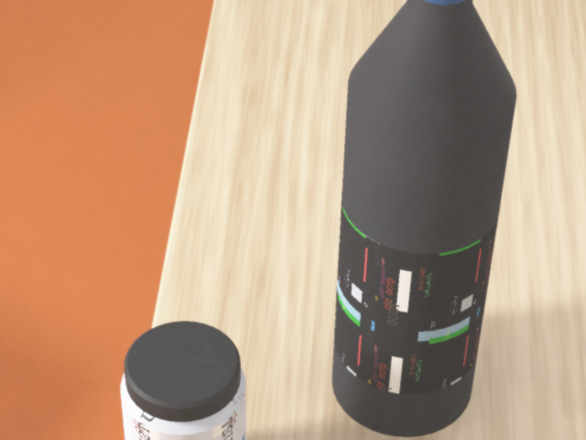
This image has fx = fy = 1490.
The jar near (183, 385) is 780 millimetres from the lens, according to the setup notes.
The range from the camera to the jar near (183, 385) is 780 millimetres.
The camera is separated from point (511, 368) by 938 millimetres.
